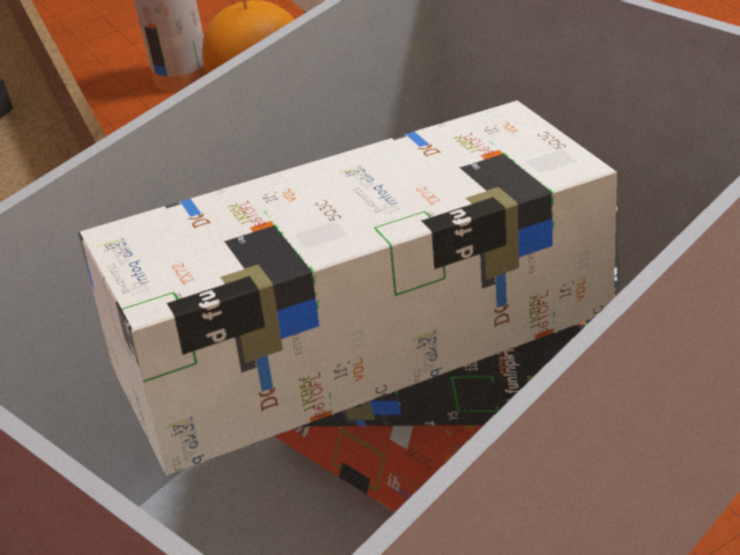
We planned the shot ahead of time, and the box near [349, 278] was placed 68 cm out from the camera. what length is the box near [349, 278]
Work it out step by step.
Distance = 68.0 cm (given)
Opposite edges: (110, 357), (615, 205)
Apparent size = √((615 − 110)² + (357 − 205)²) = 527 px
Focal length ≈ 1260 px
Actual size = distance × apparent size / focal length = 68.0 × 527 / 1260 = 28.4 cm
